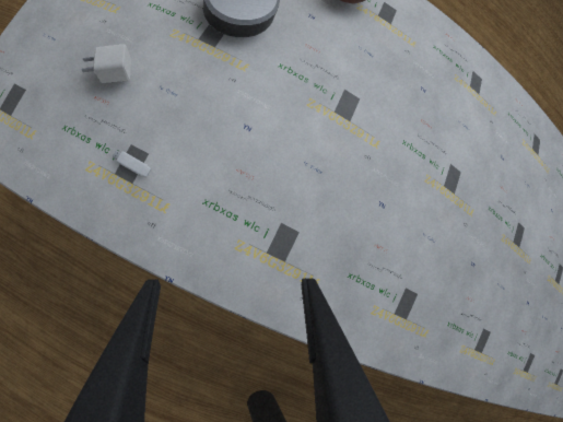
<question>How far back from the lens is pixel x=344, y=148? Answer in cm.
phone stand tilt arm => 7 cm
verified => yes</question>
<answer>36.4 cm</answer>
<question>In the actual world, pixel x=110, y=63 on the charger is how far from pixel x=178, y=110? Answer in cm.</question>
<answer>8.7 cm</answer>
